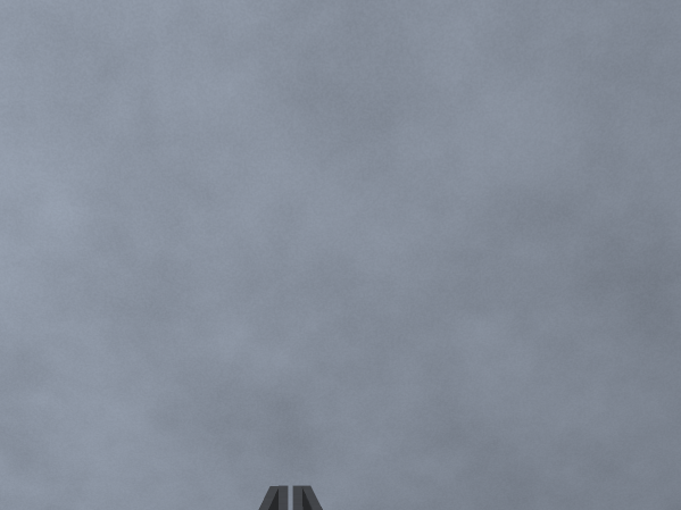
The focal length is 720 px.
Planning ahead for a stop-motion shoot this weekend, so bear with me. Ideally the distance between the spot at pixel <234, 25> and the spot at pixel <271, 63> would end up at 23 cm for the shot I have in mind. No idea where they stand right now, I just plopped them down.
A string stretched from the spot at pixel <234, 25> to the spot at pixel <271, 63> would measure 1.6 cm.
